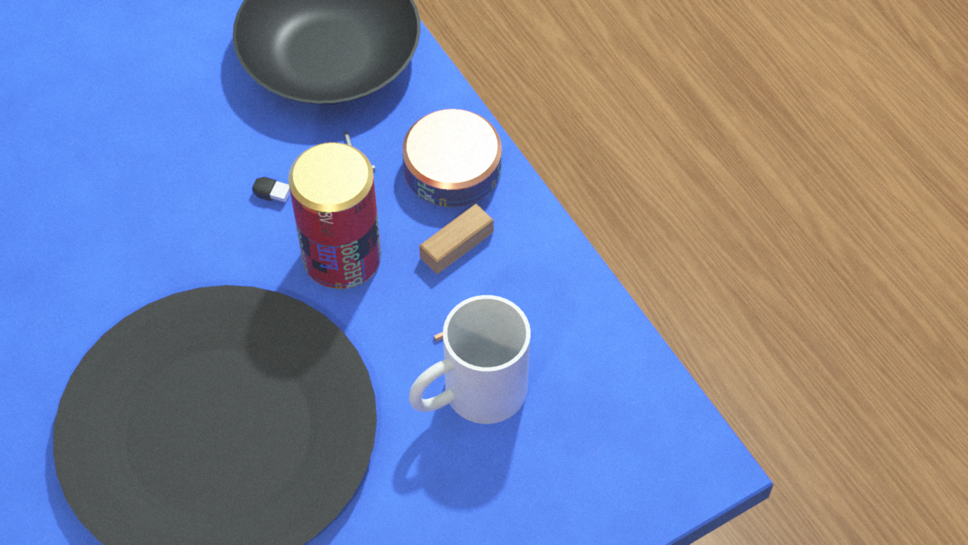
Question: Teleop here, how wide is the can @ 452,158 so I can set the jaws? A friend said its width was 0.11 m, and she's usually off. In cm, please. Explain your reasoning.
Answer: Distance from the camera ≈ 133.4 cm
Edge pixels: (402, 158), (501, 158)
Apparent size = 501 - 402 = 99 px
Focal length ≈ 1570 px
True size = distance from the camera × apparent size / focal length = 133.4 × 99 / 1570 = 8.4 cm
